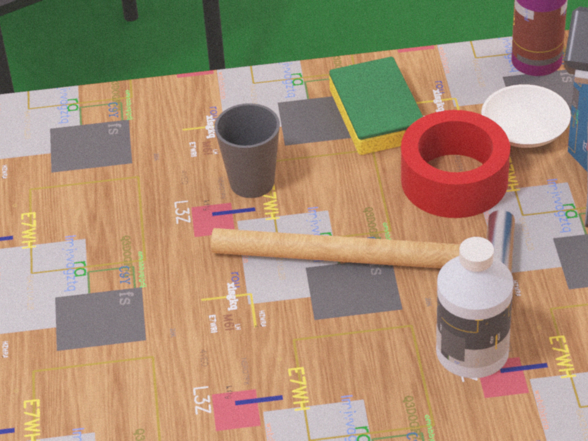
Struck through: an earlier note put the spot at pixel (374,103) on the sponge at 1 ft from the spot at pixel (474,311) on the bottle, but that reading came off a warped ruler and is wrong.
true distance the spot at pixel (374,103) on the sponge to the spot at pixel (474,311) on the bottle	1.2 ft
